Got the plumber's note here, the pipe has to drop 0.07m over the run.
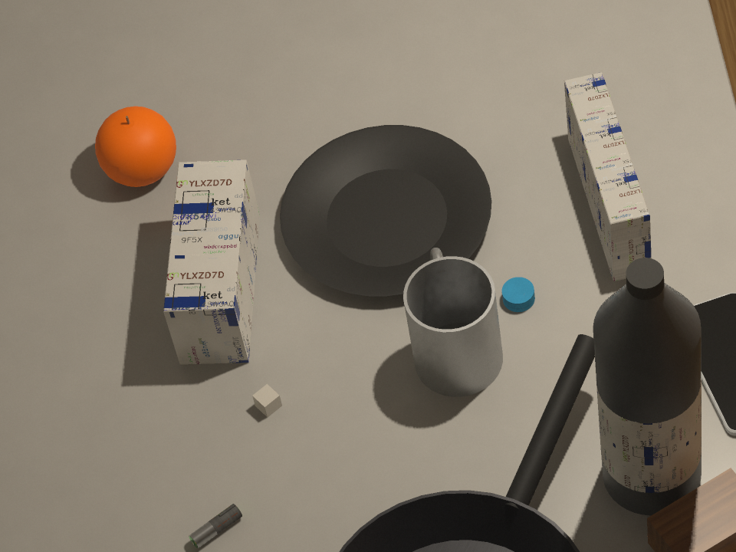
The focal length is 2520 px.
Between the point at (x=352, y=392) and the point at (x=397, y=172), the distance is 0.25m.
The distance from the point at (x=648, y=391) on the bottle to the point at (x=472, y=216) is 0.41m.
